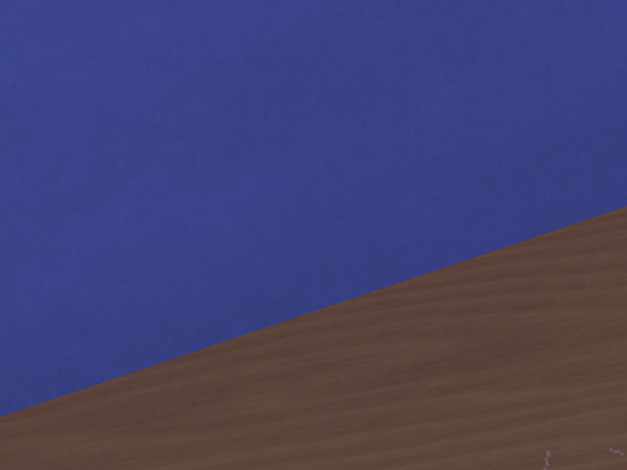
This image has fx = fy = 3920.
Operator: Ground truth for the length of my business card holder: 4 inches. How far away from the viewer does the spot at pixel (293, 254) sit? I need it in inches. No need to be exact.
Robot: 30 inches
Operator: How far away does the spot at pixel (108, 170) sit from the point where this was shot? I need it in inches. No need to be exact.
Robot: 28 inches
